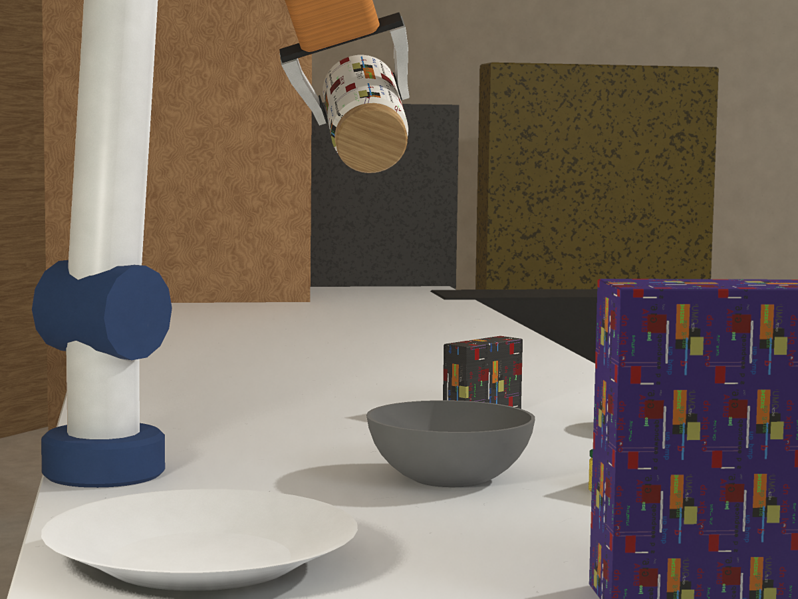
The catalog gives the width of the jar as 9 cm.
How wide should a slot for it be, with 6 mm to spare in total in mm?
96 mm.
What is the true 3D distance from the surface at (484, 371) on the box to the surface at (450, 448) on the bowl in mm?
Approximately 409 mm.
